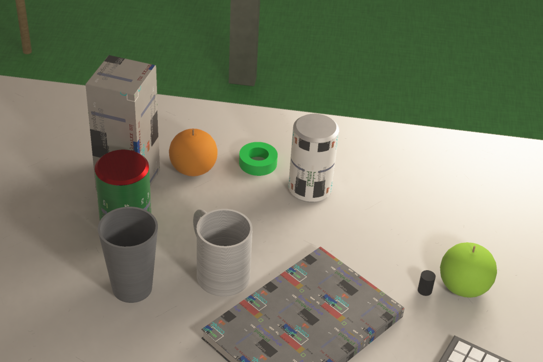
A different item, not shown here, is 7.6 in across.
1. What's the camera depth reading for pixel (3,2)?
131.4 in
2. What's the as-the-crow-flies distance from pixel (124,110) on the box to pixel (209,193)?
8 in
